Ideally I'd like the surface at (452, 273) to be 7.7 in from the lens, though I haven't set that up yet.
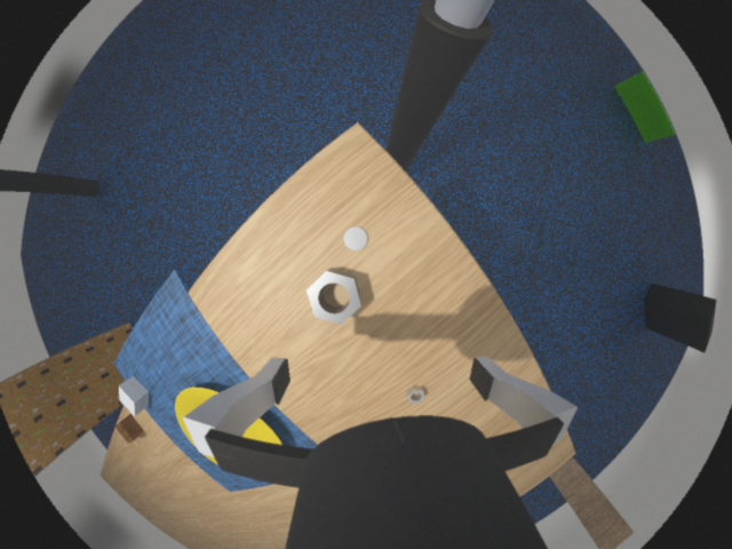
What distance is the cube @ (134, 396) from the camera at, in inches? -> 7.8
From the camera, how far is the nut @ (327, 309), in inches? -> 7.6
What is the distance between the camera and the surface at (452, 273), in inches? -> 8
